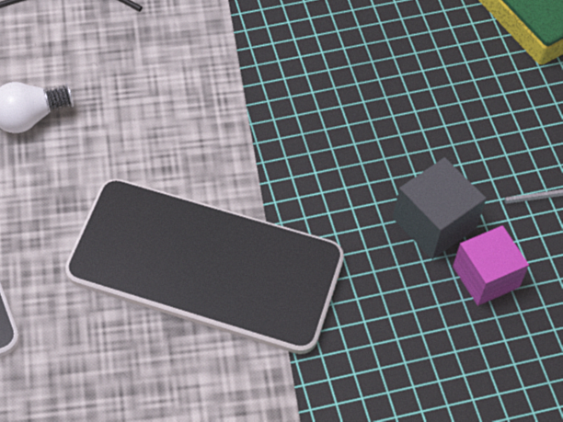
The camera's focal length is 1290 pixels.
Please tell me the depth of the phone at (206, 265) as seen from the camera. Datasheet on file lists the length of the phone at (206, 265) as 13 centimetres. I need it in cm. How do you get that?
Actual size = 13.0 cm (from the question)
Opposite edges: (83, 226), (330, 302)
Apparent size = √((330 - 83)² + (302 - 226)²) = 258 px
Depth = focal length · actual size / apparent size = 1290 · 13.0 / 258 = 65.0 cm
